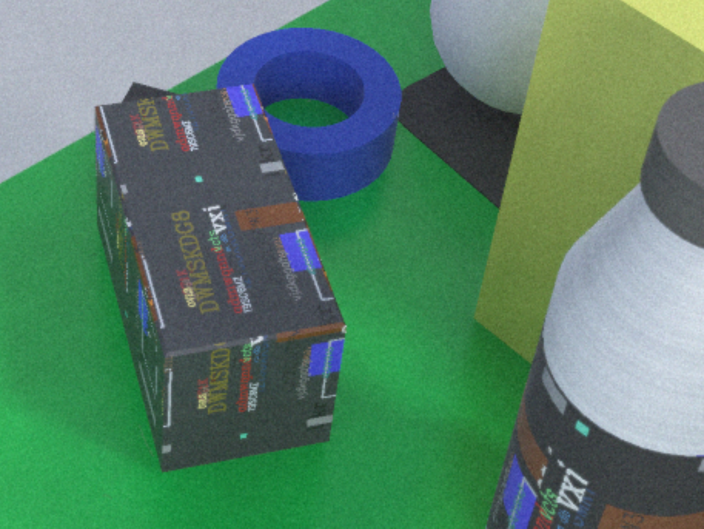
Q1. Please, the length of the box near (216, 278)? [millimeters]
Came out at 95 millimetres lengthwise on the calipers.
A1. 95

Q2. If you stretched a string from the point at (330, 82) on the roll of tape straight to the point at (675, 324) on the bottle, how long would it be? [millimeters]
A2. 215

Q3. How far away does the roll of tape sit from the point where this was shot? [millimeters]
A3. 493

